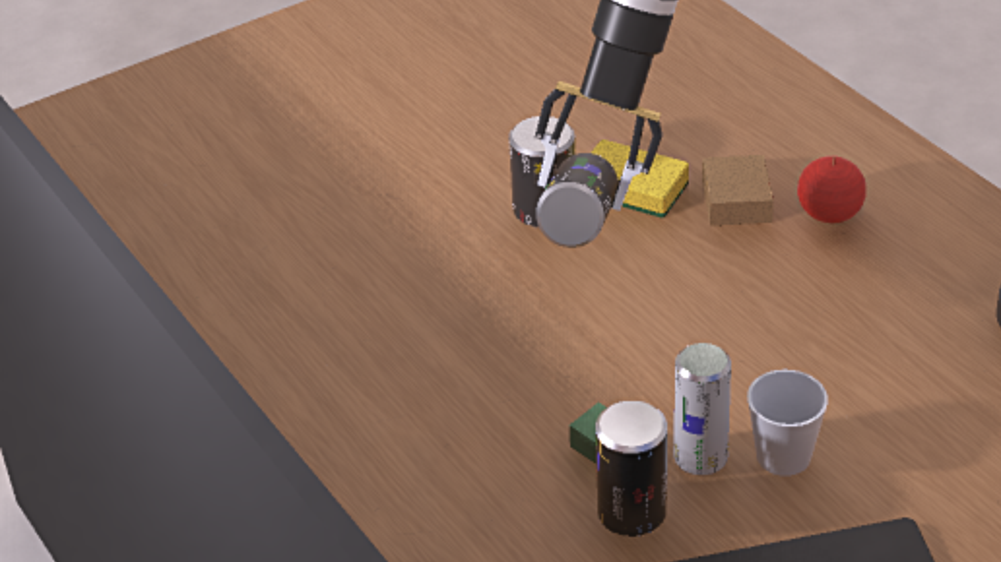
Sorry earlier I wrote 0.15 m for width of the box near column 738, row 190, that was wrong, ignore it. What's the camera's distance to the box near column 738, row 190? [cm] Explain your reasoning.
Physical size: about 7.3 cm
Endpoints: (705, 191), (769, 188)
Apparent size = sqrt((769 - 705)^2 + (191 - 188)^2) = 64 px
Focal length: about 1860 px
Distance from the camera = focal length * physical size / apparent size = 1860 * 7.3 / 64 = 212.2 cm
